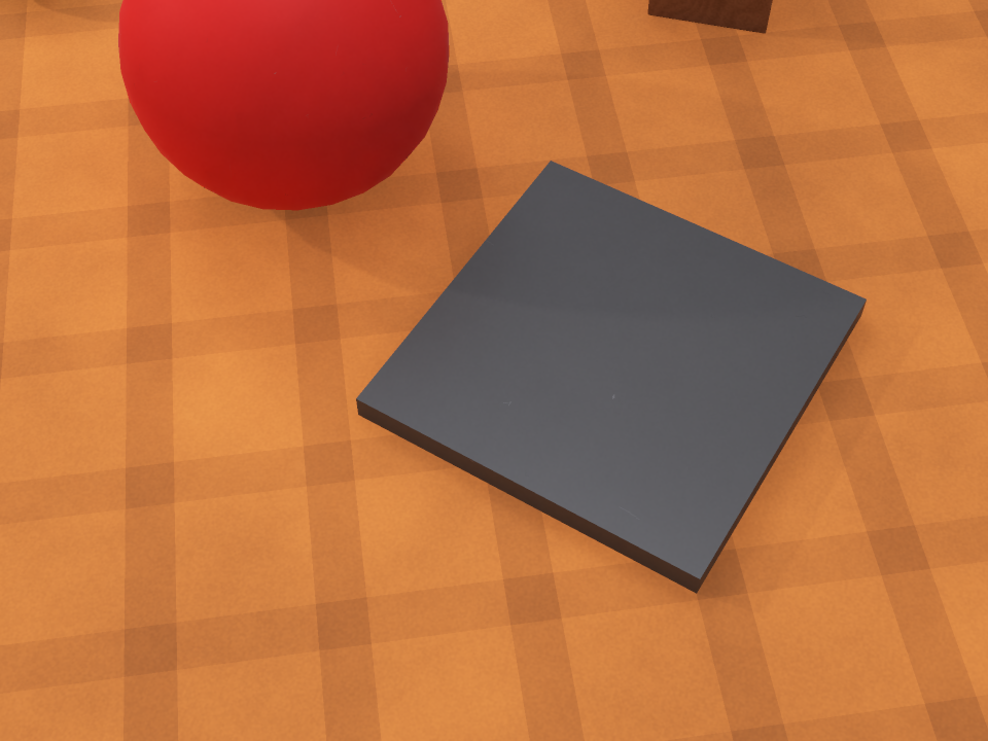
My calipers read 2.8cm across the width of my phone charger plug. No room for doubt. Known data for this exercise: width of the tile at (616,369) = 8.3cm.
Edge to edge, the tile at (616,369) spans 8.3cm.
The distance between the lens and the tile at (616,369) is 31.2cm.
